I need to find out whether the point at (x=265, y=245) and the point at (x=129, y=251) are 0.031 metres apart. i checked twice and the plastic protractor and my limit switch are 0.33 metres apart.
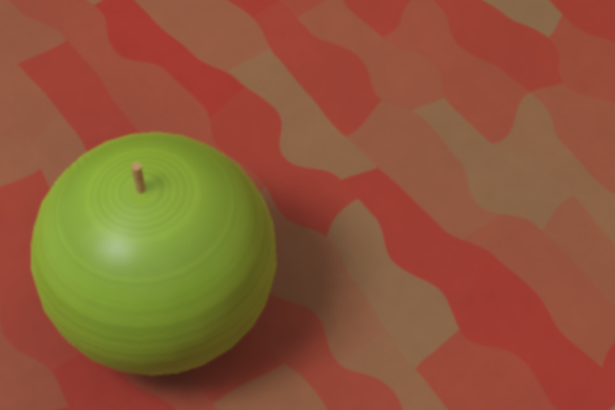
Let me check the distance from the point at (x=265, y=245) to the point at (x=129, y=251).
About 0.038 metres, straight-line.
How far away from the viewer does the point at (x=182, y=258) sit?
Roughly 0.569 metres.
